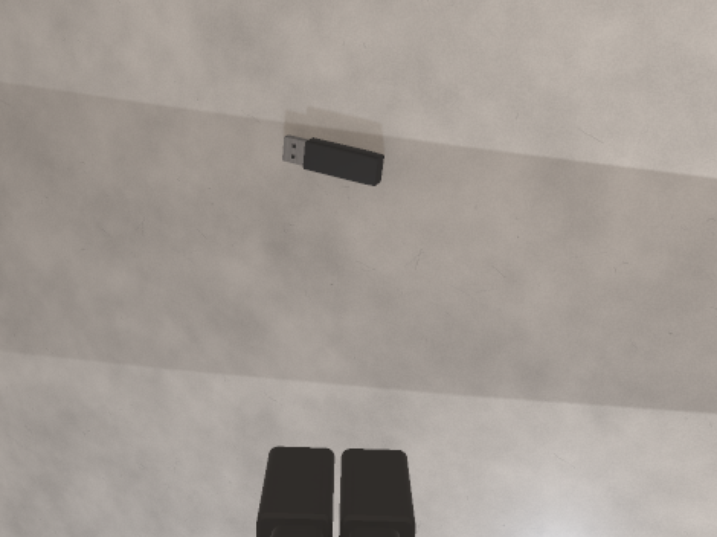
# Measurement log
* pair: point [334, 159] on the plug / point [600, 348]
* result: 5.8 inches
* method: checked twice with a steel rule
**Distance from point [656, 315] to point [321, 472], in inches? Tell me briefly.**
10.5 inches

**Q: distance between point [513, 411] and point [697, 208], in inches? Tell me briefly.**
5.1 inches

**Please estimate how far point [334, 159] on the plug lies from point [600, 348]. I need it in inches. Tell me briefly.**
Straight line: 5.8 inches.

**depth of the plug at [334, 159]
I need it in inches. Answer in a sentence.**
The depth is 14.6 inches.

